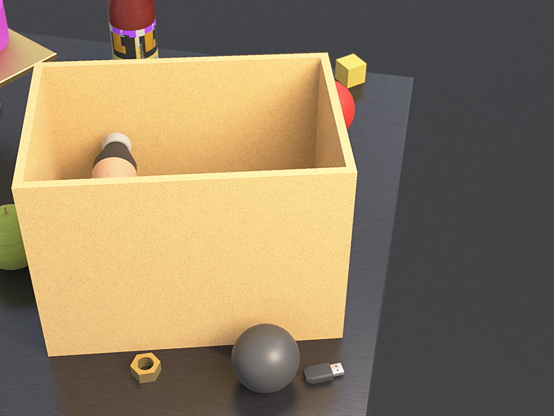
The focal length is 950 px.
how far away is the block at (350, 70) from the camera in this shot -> 51.8 inches
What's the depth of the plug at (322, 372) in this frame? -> 36.8 inches
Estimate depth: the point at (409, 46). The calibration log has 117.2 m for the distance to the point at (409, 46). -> That 117.2 m doesn't fit this picture. I'd estimate 117.2 inches.
